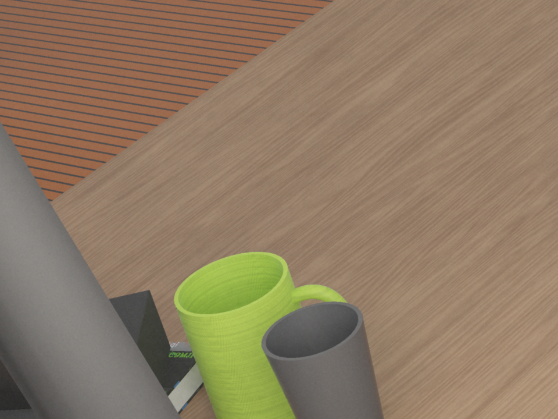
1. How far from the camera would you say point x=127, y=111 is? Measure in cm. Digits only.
392
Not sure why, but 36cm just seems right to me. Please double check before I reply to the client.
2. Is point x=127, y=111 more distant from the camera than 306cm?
yes
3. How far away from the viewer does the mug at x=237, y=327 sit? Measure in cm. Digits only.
180
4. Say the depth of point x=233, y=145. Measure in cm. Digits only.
225
